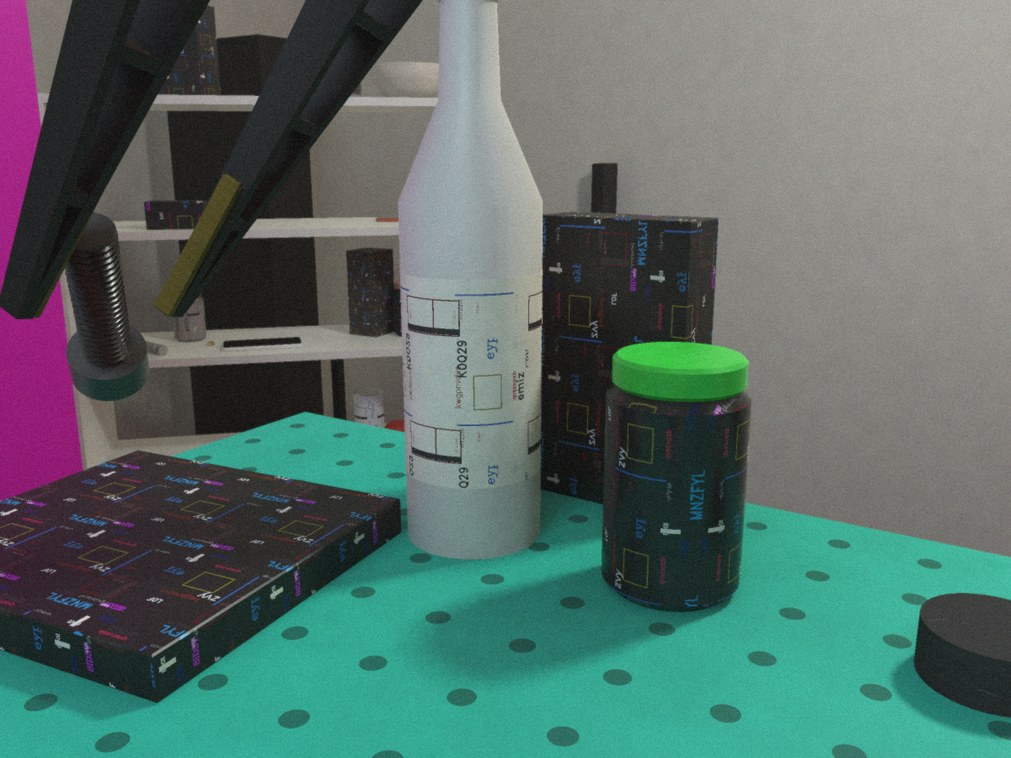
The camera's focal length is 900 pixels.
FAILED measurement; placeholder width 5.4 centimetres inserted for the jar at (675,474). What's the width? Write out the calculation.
Distance from the camera: about 42.4 cm
Endpoints: (604, 474), (746, 479)
Size in pixels = sqrt((746 - 604)^2 + (479 - 474)^2) = 142 px
Actual size = distance from the camera * size in pixels / focal length = 42.4 * 142 / 900 = 6.7 cm
